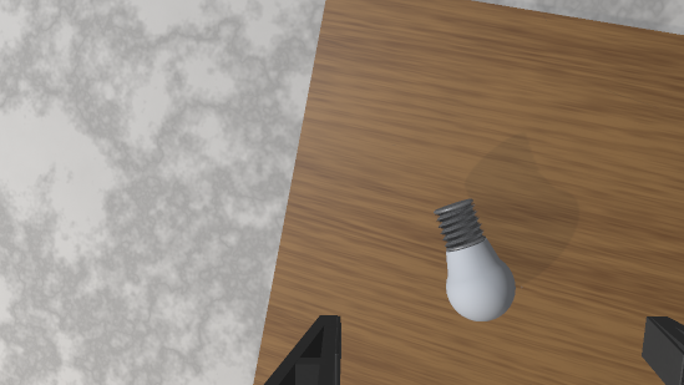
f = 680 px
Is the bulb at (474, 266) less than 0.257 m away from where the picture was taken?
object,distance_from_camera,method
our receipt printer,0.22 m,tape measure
No
